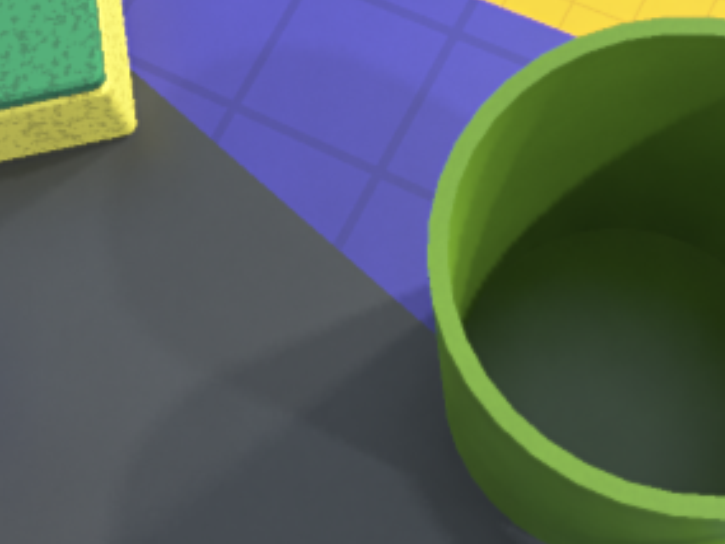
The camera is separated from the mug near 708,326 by 11.2 inches.
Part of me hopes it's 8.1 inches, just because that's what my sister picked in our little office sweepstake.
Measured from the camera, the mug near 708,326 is 11.2 inches away.
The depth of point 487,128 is 7.8 inches.
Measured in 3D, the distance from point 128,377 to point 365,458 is 2.3 inches.
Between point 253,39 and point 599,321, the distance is 4.3 inches.
